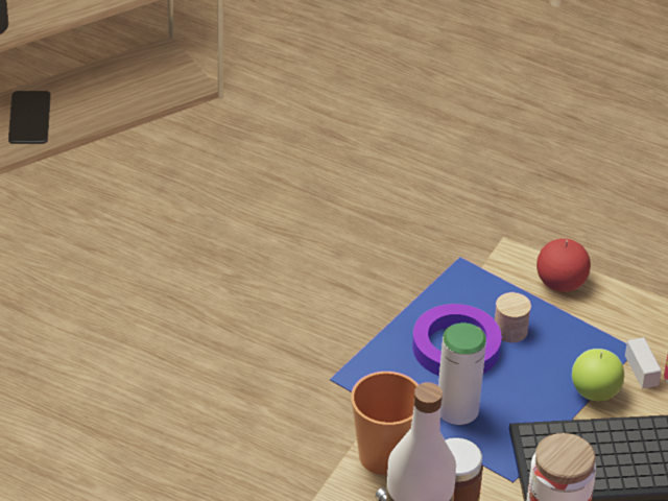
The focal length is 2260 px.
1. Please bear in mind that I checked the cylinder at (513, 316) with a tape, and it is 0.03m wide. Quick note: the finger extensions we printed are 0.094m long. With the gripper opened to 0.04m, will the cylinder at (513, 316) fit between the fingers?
Yes
